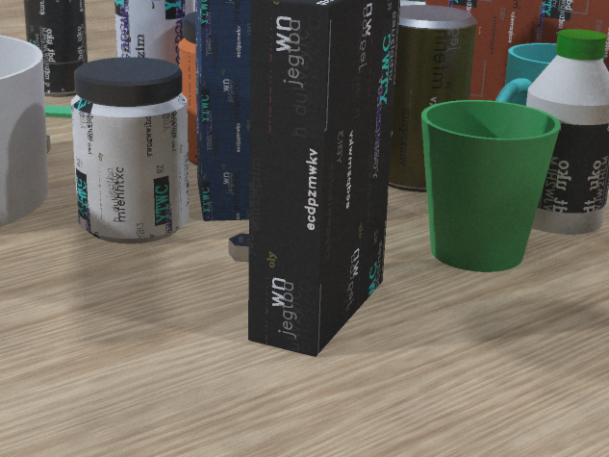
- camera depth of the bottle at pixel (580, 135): 64.7 cm
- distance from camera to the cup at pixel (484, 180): 58.6 cm
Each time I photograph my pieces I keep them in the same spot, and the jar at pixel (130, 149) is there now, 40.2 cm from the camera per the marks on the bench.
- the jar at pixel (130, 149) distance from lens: 40.2 cm
